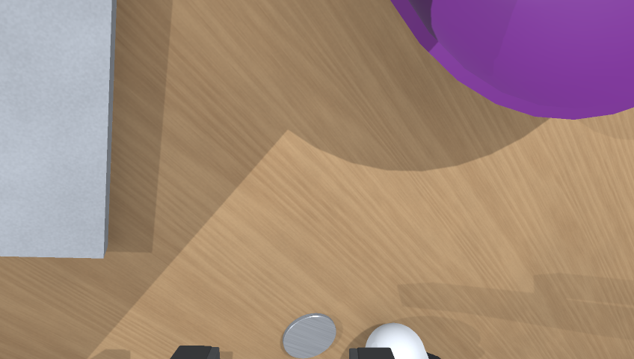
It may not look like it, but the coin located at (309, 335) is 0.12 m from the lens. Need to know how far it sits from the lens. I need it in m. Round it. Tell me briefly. The depth is 0.12 m.
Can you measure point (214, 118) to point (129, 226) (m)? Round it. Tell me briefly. It comes to 0.03 m.
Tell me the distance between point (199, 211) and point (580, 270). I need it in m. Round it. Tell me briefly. 0.14 m
